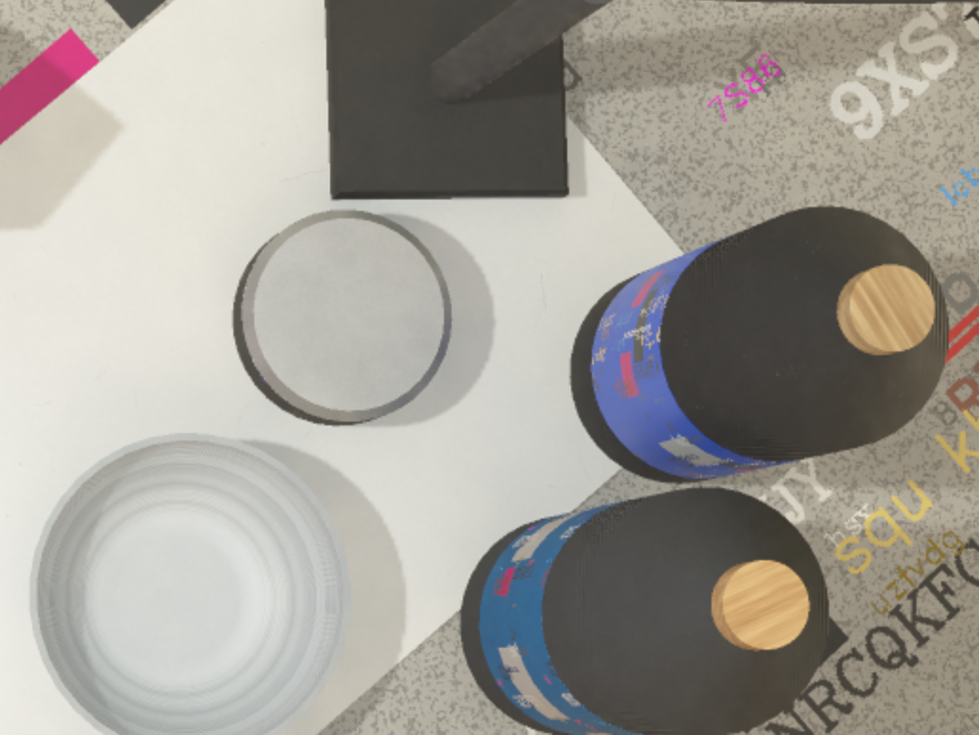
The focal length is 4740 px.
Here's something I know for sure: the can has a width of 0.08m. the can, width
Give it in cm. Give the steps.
True size: about 8.0 cm, as given
There's nothing to calculate: the width is 8.0 cm.
